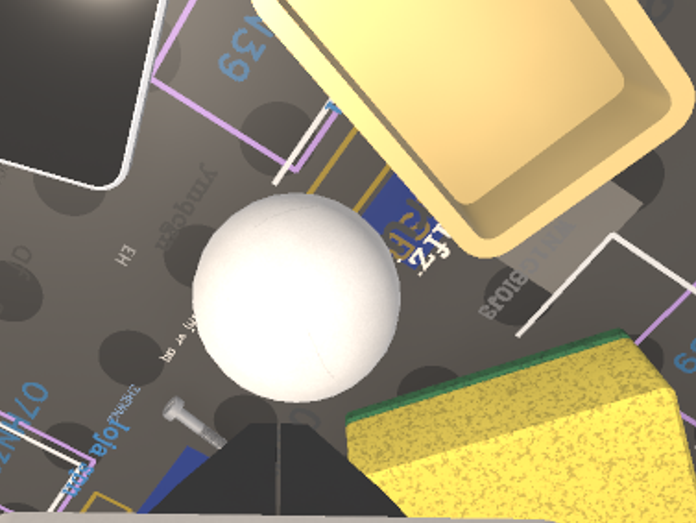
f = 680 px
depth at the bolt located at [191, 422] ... 27.4 centimetres.
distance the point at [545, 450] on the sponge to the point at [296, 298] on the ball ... 11.2 centimetres.
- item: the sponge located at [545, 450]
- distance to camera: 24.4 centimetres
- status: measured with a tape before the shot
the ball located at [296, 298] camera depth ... 18.8 centimetres.
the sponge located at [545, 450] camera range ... 24.4 centimetres.
